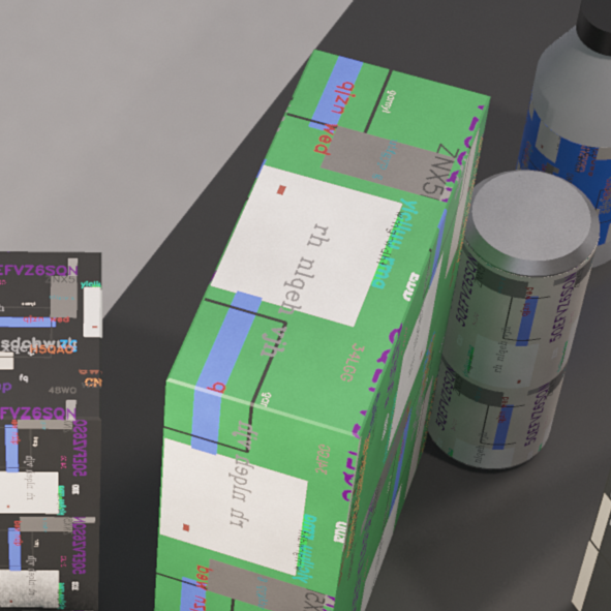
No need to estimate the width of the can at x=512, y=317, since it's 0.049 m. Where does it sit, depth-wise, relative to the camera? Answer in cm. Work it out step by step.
Physical size ≈ 4.9 cm (from the question)
Edge pixels: (451, 309), (574, 332)
Size in the image = sqrt((574 - 451)^2 + (332 - 309)^2) = 125 px
Focal length ≈ 2640 px
Depth = focal length * physical size / size in the image = 2640 * 4.9 / 125 = 103.5 cm
